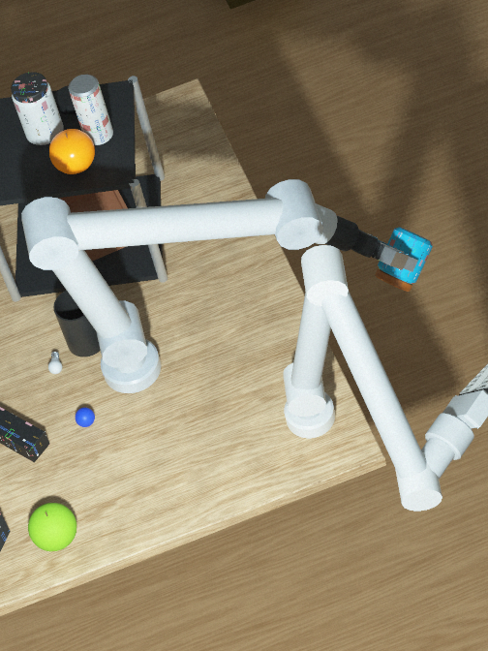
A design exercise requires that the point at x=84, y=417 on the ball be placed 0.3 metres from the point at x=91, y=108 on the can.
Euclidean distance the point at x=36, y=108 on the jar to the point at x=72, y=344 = 0.43 metres
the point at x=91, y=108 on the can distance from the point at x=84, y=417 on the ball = 0.53 metres
